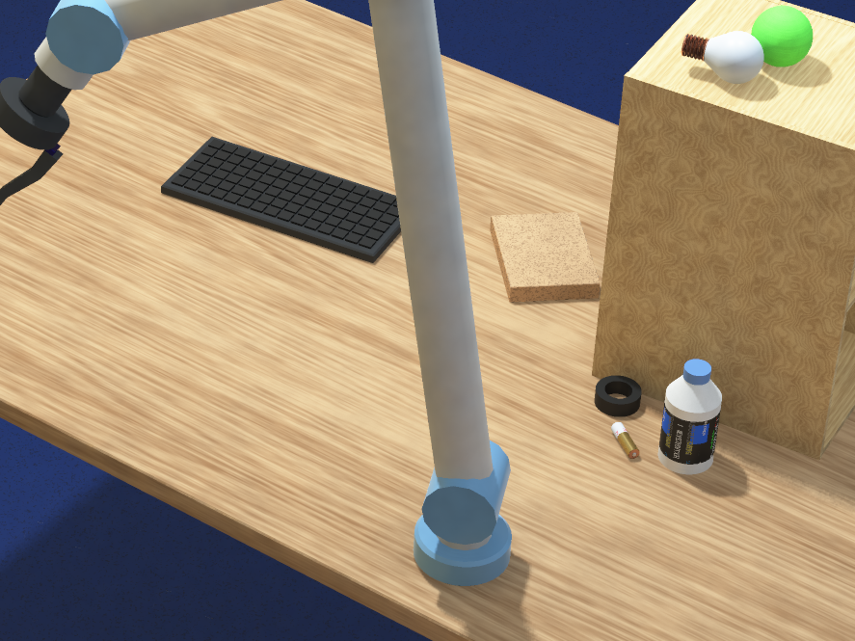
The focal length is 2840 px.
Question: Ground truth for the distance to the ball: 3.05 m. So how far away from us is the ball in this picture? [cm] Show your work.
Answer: Distance from the camera ≈ 305.0 cm (your figure)
There's nothing to calculate: the depth is 305.0 cm.
